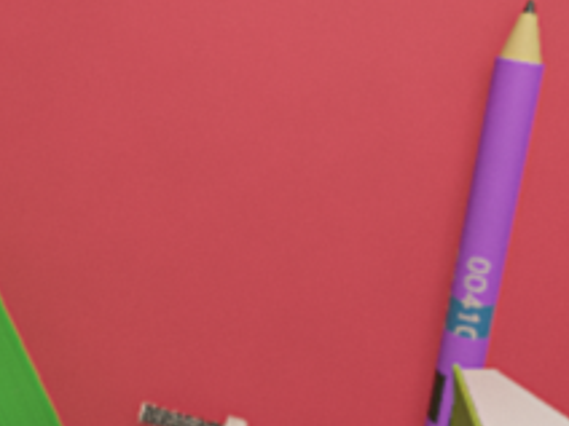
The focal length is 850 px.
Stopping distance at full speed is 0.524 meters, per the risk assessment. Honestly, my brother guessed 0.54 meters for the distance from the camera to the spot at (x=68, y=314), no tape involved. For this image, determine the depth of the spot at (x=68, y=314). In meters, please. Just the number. 0.194
